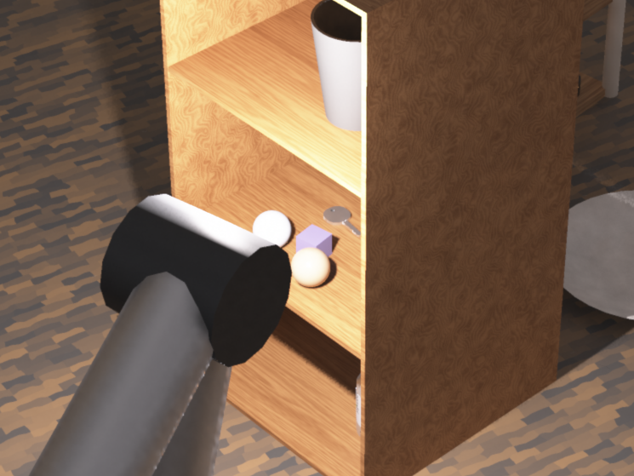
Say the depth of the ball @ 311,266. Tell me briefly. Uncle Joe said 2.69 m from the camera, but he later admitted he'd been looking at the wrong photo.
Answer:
About 2.24 m.
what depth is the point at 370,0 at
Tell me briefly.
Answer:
Around 1.95 m.
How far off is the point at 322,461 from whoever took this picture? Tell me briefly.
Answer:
The camera is 2.35 m from the point at 322,461.
